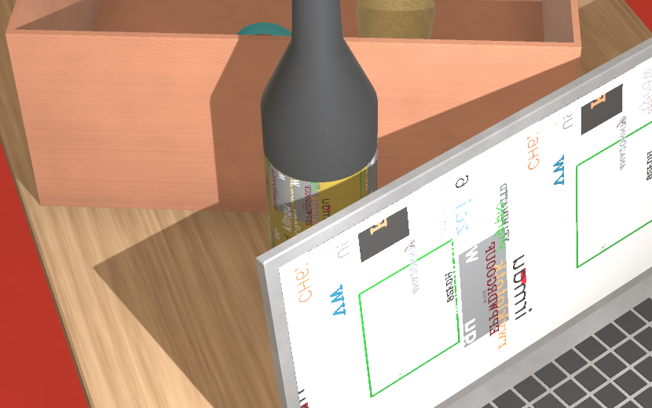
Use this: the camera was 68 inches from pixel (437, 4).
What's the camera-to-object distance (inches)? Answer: 68
